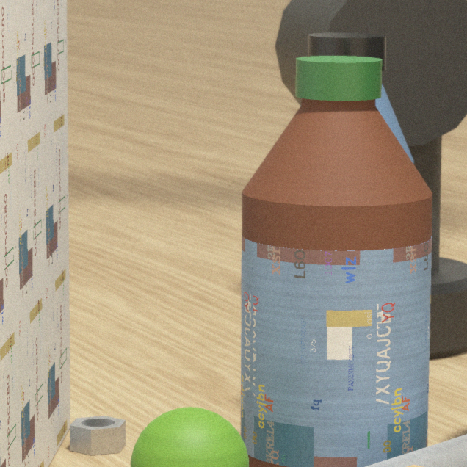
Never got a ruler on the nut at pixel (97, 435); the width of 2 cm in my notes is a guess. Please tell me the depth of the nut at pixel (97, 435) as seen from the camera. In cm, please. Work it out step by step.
True size: about 2.1 cm
Edge pixels: (70, 435), (125, 435)
Size in the image = 125 - 70 = 55 px
Focal length: about 2140 px
Distance from the camera = focal length * true size / size in the image = 2140 * 2.1 / 55 = 81.7 cm
